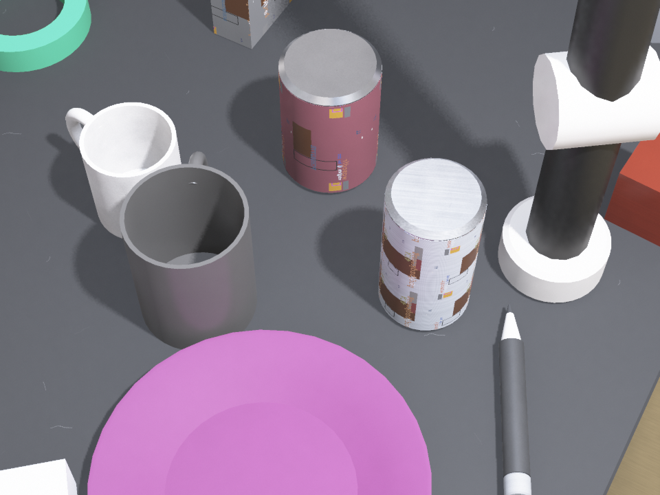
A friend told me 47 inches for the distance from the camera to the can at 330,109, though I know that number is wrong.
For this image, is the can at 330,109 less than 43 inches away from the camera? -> Yes
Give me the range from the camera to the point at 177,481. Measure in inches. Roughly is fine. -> 30 inches
